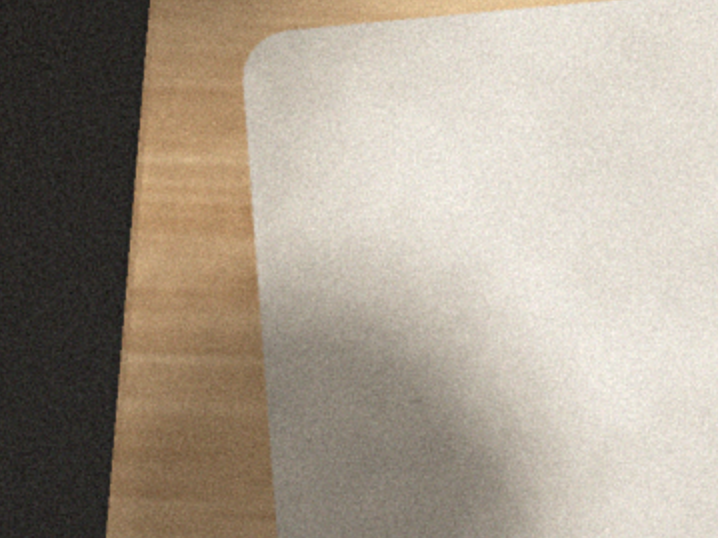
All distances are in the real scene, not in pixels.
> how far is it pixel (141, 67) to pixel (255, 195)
The straight-line distance between pixel (141, 67) and pixel (255, 195) is 90.2 centimetres.
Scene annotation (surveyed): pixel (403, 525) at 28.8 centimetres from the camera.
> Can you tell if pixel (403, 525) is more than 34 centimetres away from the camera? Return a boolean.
false
